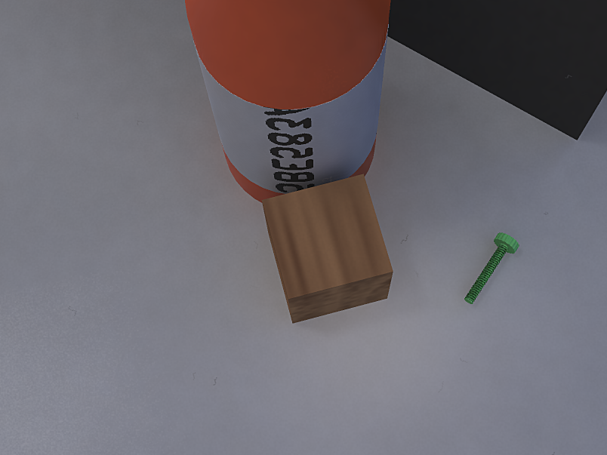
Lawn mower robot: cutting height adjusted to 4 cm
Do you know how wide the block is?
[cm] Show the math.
Distance from the camera ≈ 26.2 cm
Endpoints: (276, 261), (381, 234)
Size in pixels = √((381 - 276)² + (261 - 234)²) = 108 px
Focal length ≈ 980 px
Actual size = distance from the camera · size in pixels / focal length = 26.2 · 108 / 980 = 2.9 cm
